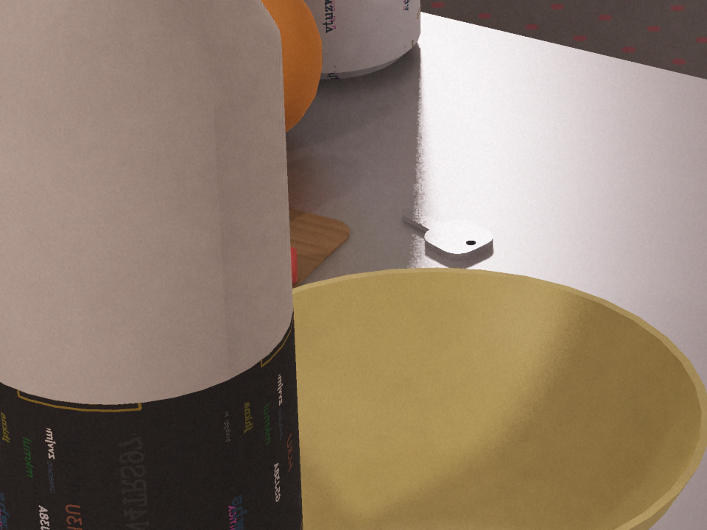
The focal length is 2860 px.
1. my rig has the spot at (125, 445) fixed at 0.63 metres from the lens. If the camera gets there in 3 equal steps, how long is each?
0.21 metres
